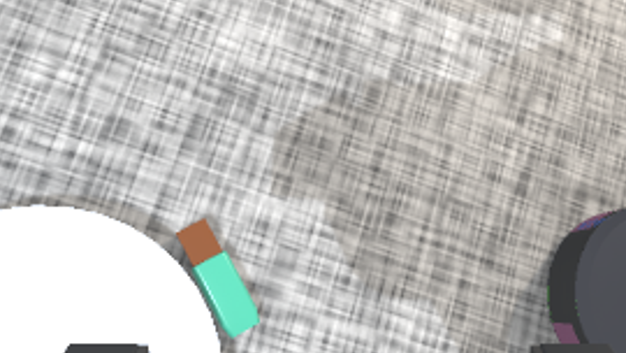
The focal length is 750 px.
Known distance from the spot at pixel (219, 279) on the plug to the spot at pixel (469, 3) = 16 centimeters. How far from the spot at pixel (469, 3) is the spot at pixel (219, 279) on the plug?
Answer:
16 centimeters
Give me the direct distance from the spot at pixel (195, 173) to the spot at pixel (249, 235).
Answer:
3 centimeters
